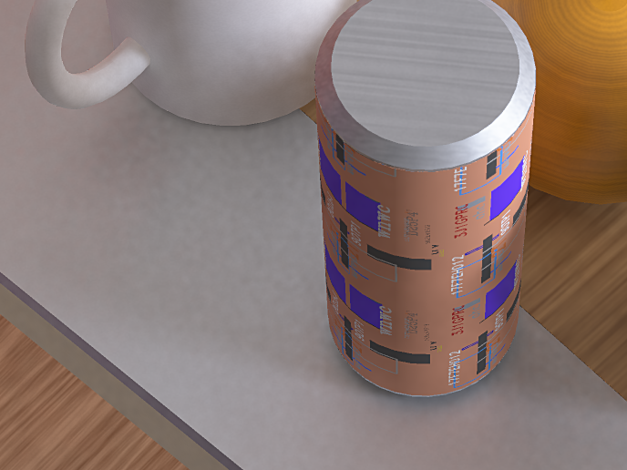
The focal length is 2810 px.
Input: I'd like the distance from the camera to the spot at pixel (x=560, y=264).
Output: 793 mm
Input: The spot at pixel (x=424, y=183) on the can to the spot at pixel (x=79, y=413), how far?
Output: 948 mm
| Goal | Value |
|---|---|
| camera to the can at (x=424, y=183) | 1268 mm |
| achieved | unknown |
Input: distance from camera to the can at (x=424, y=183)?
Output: 666 mm
